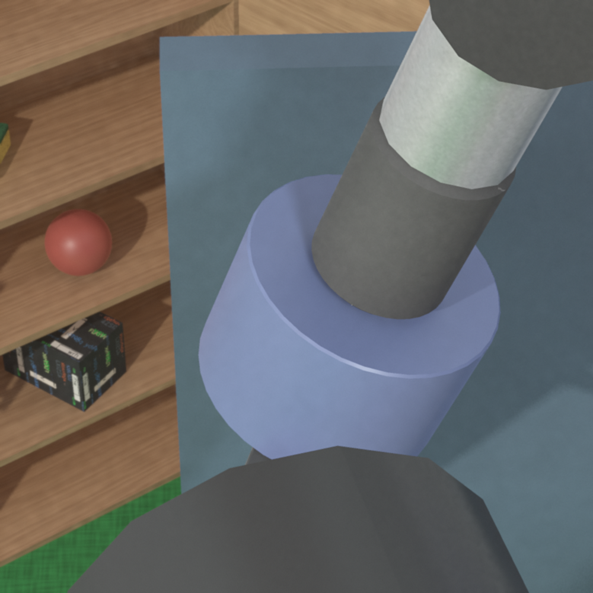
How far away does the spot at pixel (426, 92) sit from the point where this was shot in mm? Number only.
433
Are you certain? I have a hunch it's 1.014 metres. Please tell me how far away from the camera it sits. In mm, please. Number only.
433
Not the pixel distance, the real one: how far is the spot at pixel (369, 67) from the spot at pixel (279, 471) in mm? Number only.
311
